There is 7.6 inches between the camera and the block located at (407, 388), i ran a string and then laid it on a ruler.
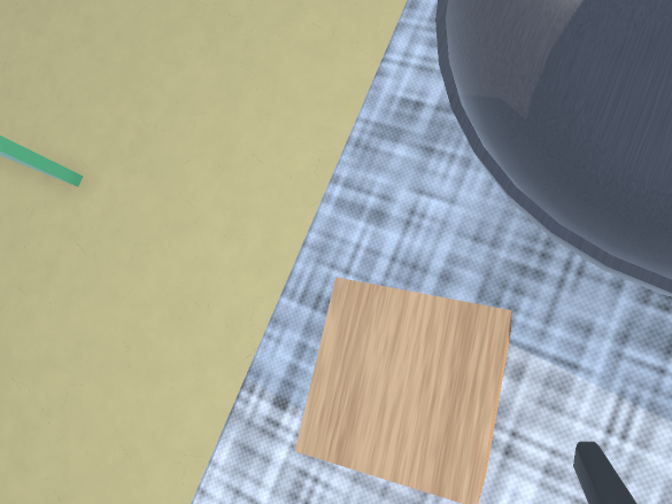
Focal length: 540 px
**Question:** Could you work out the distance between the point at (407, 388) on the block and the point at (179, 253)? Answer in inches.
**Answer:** It comes to 60.8 inches.

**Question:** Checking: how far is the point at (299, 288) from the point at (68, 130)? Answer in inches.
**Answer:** 75.7 inches

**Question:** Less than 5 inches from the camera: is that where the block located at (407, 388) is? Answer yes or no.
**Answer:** No

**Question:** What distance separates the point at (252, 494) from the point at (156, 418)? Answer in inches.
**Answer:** It comes to 55.2 inches.

